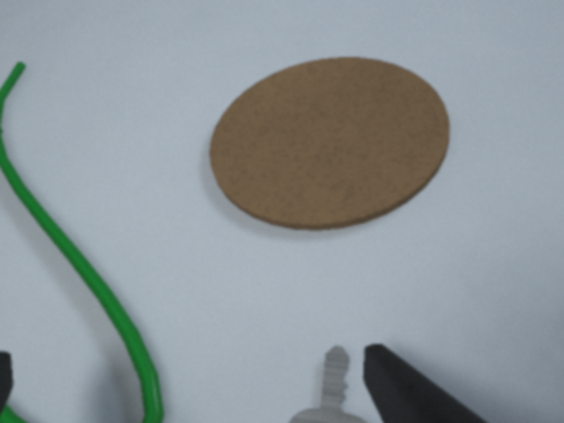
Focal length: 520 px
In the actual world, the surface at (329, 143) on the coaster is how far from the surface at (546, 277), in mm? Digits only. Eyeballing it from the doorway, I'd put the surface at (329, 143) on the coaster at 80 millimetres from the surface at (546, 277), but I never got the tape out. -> 90
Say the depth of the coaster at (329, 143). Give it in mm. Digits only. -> 223
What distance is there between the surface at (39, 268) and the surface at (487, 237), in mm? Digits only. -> 175
